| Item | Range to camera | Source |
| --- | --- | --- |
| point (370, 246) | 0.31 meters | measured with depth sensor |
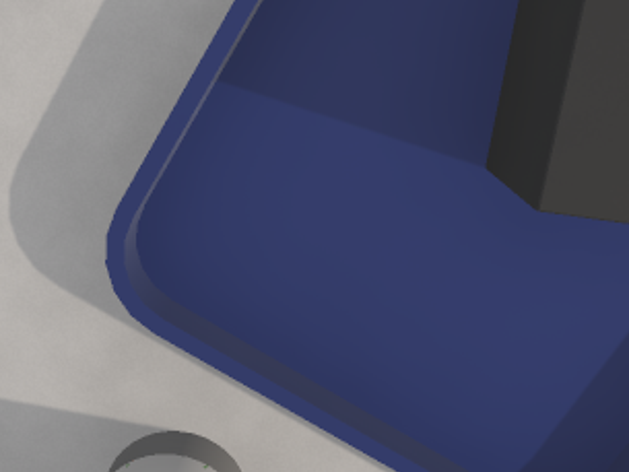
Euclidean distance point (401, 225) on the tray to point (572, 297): 0.068 meters
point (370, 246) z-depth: 0.31 meters
